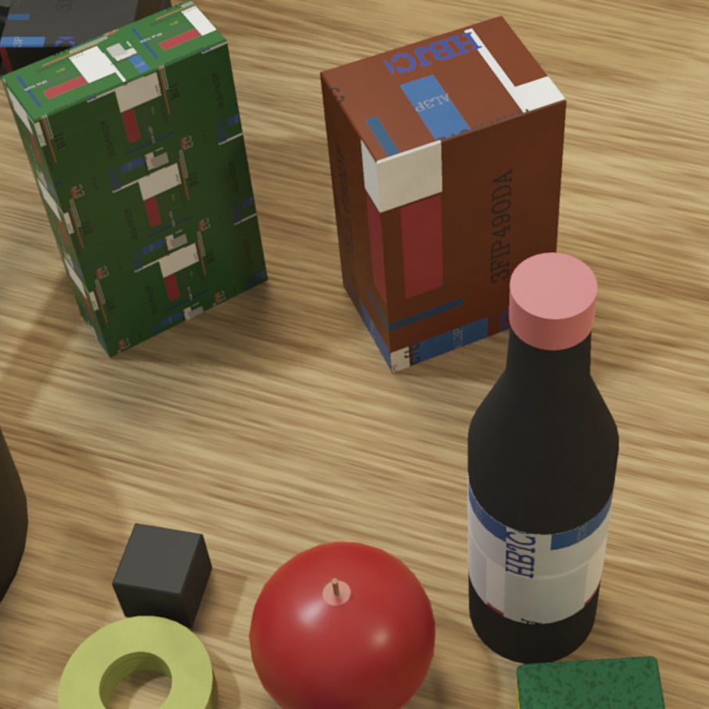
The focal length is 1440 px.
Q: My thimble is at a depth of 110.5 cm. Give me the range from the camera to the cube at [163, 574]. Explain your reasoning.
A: True size: about 4.3 cm
Endpoints: (118, 567), (206, 582)
Size in the image = sqrt((206 - 118)^2 + (582 - 567)^2) = 89 px
Depth = focal length * true size / size in the image = 1440 * 4.3 / 89 = 69.6 cm
